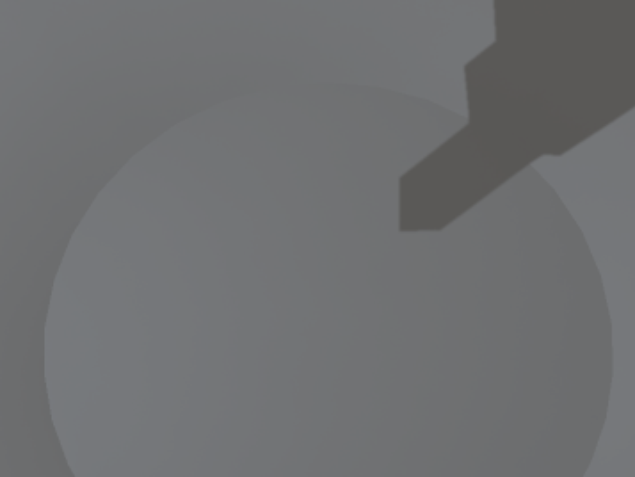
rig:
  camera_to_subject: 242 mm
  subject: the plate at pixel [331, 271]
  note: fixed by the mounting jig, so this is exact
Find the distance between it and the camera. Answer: 242 mm
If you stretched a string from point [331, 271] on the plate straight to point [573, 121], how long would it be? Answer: 79 mm
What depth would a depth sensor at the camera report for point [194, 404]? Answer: 250 mm
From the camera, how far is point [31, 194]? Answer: 235 mm
